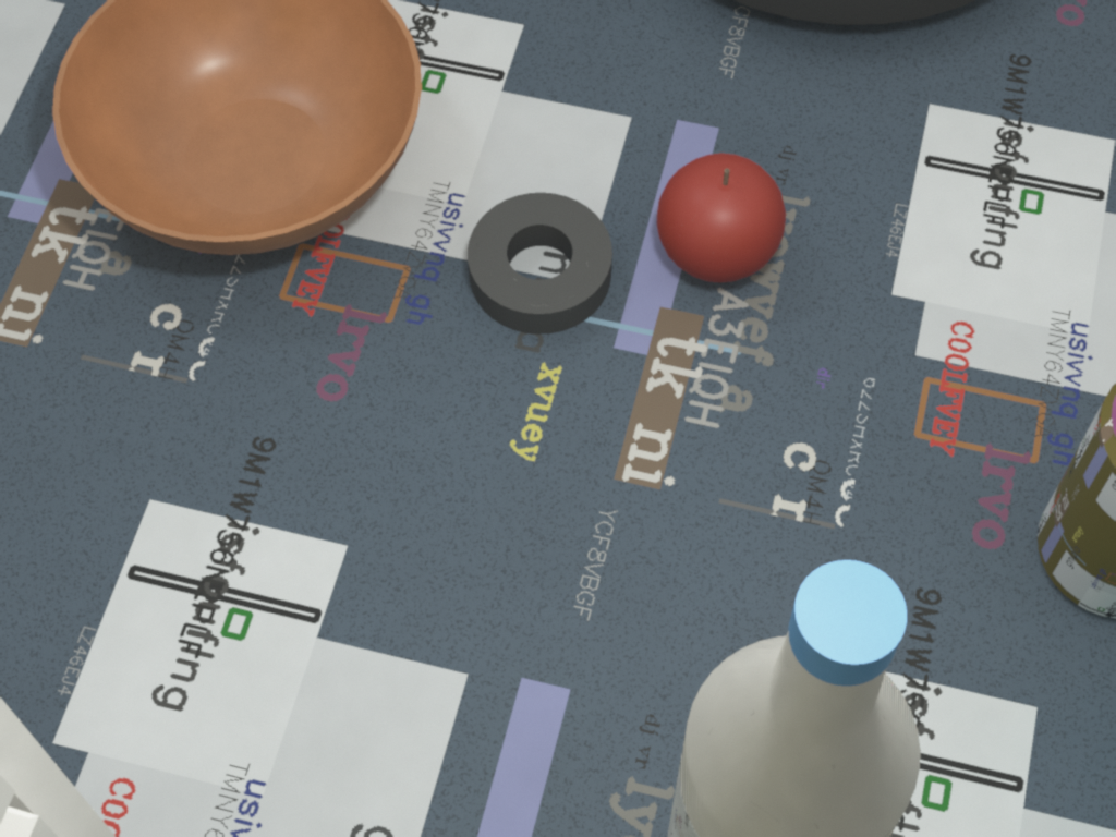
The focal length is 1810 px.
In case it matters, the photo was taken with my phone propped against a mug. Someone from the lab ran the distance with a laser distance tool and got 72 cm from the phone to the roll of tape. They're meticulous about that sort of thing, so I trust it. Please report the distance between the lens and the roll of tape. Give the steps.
Distance = 72.0 cm (from the question)
No estimate is needed, so the answer is 72.0 cm.
